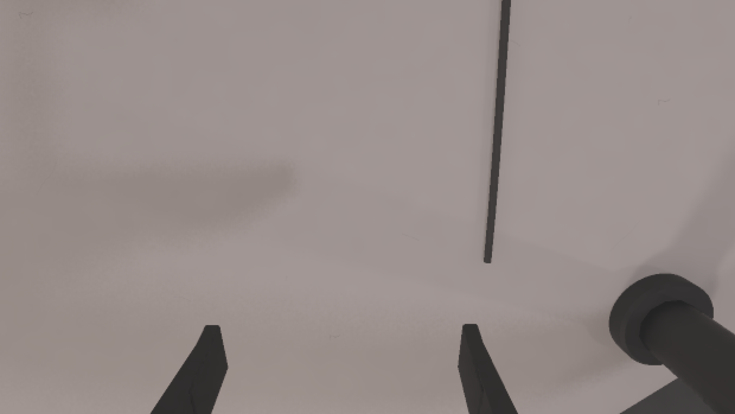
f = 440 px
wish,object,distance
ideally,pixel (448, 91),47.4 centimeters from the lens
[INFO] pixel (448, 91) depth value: 34.5 centimeters
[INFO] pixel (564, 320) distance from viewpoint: 41.9 centimeters
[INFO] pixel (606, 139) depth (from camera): 36.7 centimeters
